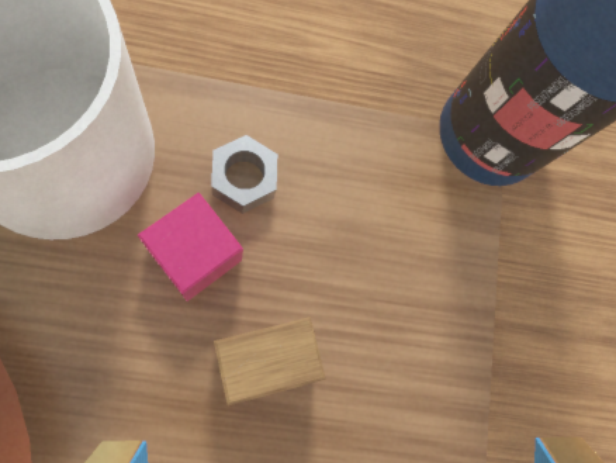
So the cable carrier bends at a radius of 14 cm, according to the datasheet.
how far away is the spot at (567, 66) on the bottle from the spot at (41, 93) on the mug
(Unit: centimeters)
19.8 cm
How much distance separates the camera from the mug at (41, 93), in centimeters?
24.8 cm
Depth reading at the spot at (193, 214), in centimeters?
22.1 cm
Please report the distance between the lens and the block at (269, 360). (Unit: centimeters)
20.9 cm
